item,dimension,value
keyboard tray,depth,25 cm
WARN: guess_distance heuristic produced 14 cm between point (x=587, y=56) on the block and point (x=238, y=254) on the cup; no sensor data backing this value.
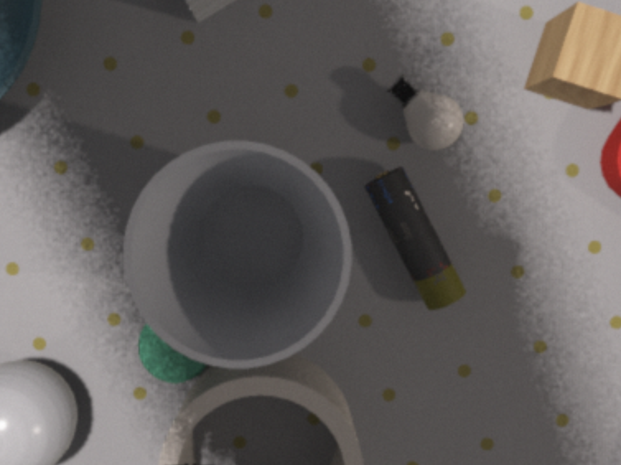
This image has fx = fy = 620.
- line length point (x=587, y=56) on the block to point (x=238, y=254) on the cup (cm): 19
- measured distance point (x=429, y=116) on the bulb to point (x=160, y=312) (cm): 15
